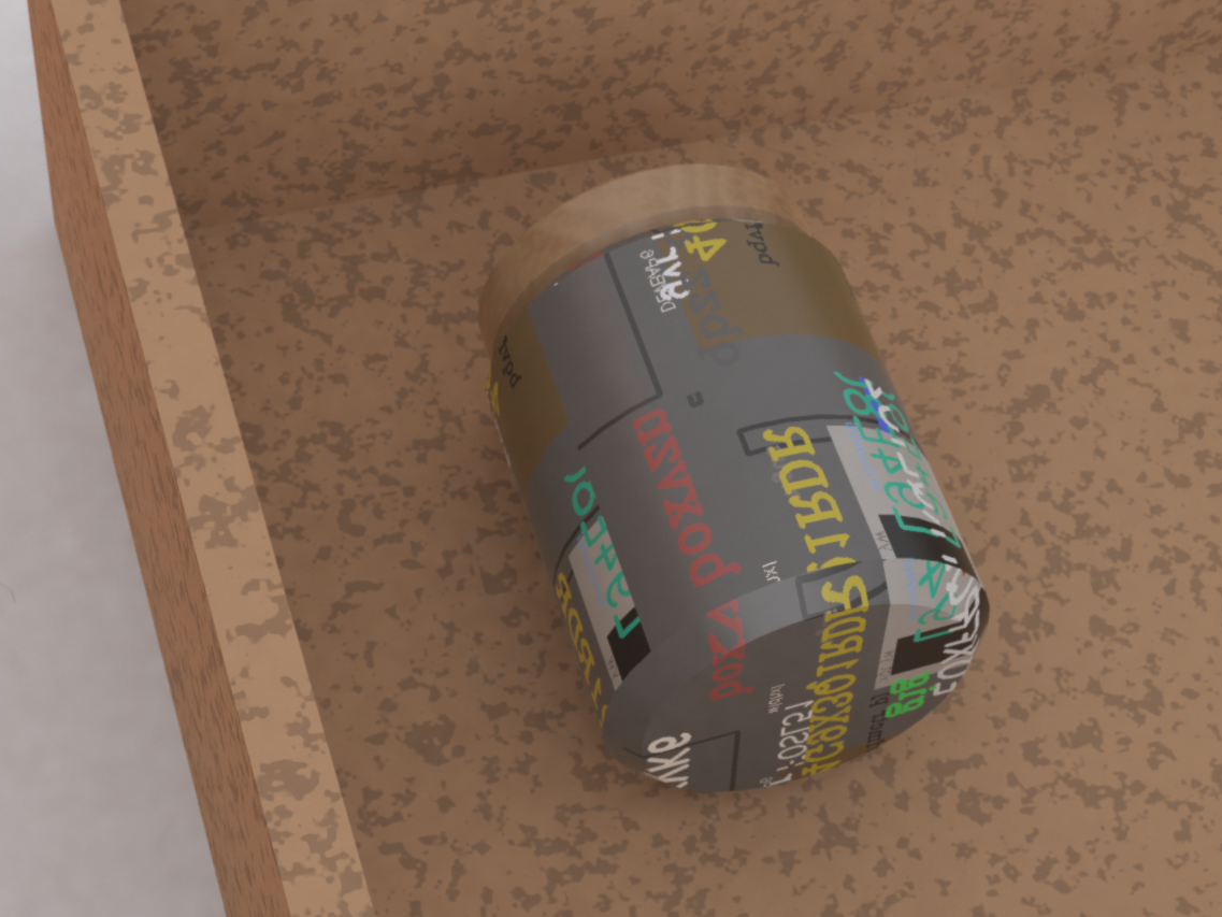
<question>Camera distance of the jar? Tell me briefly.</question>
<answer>49.9 centimeters from the camera.</answer>
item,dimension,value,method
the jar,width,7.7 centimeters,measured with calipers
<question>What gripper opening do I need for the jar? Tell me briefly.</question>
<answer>Using the given value, 7.7 centimeters.</answer>
